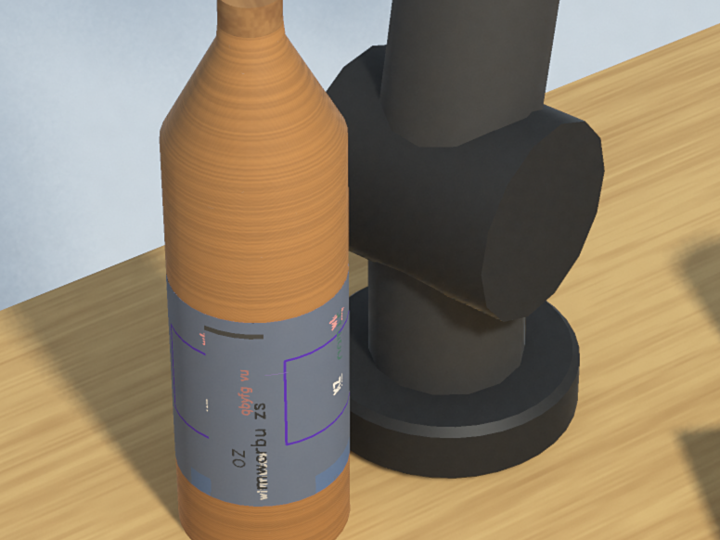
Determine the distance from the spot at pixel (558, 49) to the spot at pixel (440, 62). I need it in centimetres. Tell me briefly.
Straight line: 165 cm.

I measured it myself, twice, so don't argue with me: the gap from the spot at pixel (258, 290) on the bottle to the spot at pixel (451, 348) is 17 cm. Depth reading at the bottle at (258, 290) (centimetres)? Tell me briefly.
The depth is 140 cm.

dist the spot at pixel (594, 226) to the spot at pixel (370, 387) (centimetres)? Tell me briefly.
23 cm

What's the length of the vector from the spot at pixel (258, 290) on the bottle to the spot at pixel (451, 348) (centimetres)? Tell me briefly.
Based on your figure, 17 cm.

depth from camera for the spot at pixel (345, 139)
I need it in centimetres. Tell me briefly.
The depth is 139 cm.

